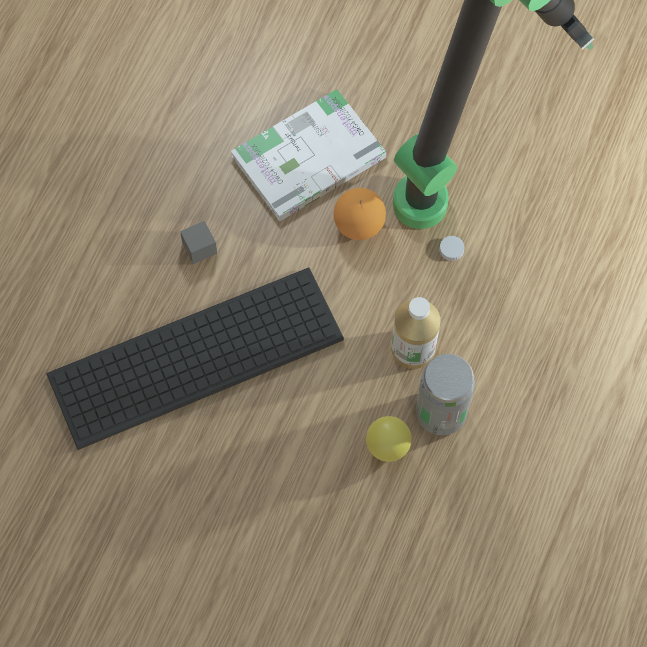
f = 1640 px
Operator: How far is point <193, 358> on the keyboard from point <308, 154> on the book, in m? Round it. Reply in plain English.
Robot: The straight-line distance between point <193, 358> on the keyboard and point <308, 154> on the book is 0.4 m.
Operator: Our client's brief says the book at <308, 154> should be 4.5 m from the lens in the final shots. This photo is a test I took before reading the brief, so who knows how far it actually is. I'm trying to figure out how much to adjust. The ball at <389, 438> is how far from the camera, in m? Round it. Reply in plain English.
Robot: The ball at <389, 438> sits 2.4 m from the camera.
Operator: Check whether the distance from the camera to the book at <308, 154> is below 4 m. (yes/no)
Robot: yes
